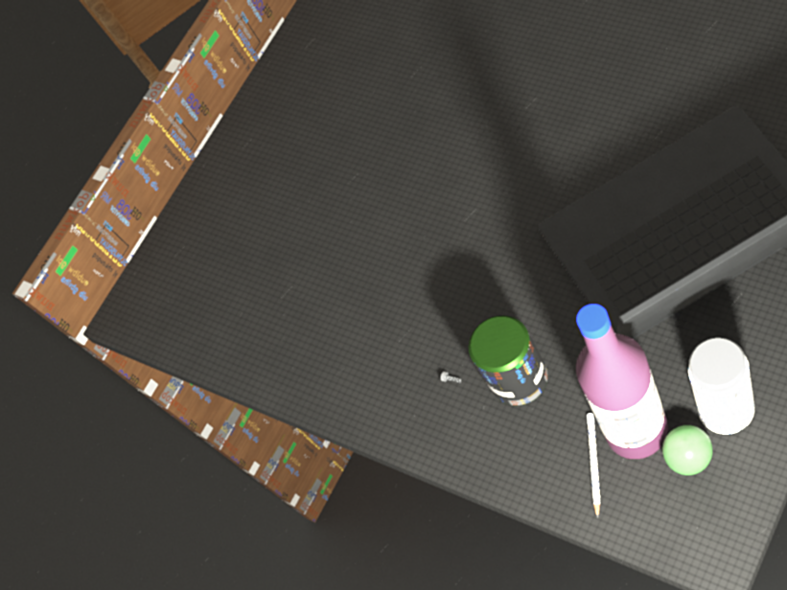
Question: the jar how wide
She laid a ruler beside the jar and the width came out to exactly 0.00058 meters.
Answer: It looks closer to 0.06 meters, so I'd double-check that 0.00058 meters.

